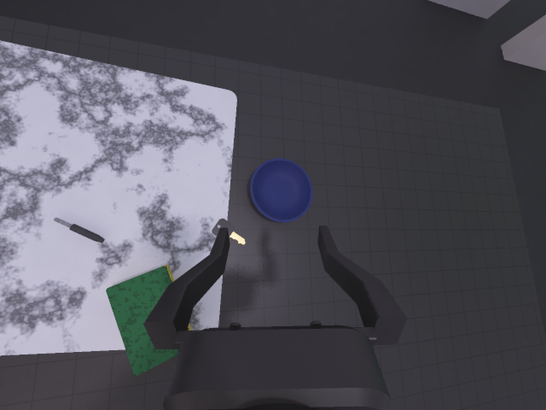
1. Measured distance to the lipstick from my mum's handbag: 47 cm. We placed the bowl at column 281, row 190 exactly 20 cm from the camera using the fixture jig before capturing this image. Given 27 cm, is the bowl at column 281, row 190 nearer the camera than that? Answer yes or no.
Yes
